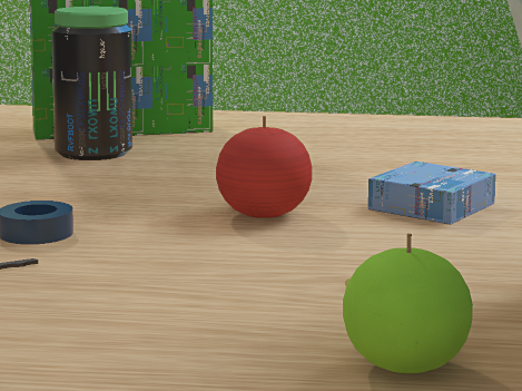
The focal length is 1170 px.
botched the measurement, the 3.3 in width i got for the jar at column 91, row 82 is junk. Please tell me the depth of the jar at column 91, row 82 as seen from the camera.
44.1 in
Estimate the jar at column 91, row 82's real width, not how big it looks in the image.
2.9 in
